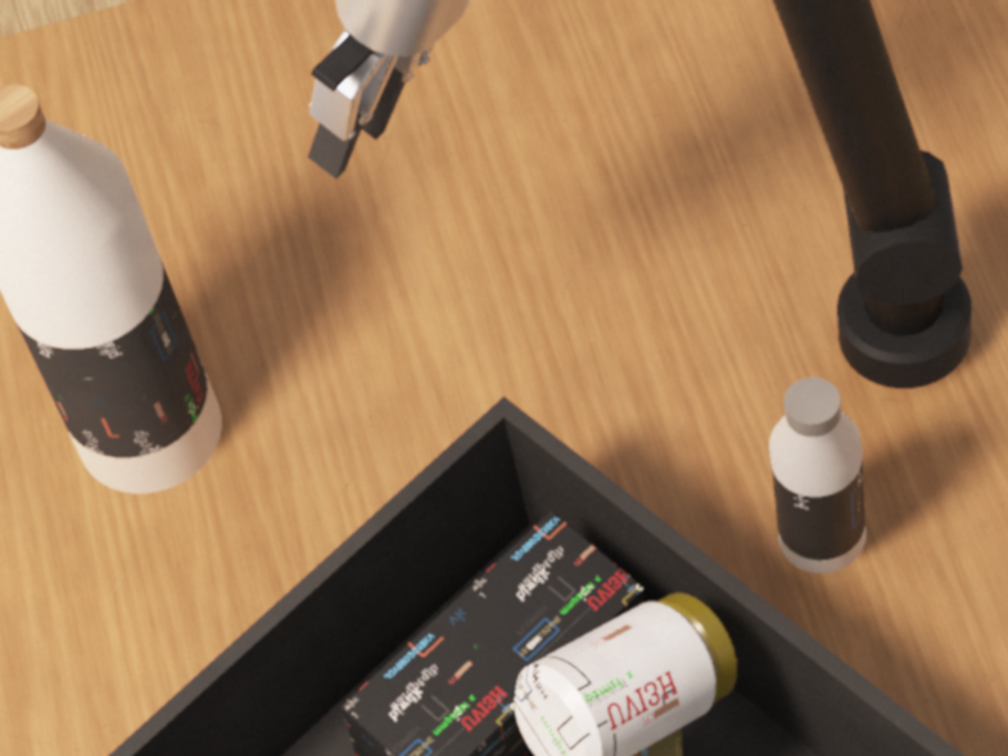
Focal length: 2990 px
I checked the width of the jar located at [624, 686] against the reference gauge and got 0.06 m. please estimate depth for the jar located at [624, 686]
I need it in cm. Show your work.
True span = 6.0 cm (your figure)
Edge pixels: (595, 631), (657, 740)
Span in pixels = √((657 − 595)² + (740 − 631)²) = 125 px
Distance from the camera = focal length × true span ÷ span in pixels = 2990 × 6.0 ÷ 125 = 143.5 cm
